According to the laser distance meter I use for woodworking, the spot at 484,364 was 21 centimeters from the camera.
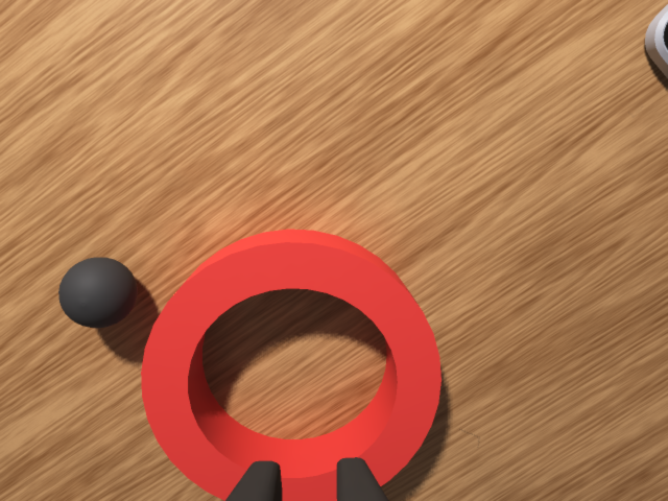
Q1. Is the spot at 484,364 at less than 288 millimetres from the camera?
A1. Yes.

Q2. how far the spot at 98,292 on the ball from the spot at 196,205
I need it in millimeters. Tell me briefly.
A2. It comes to 48 millimetres.

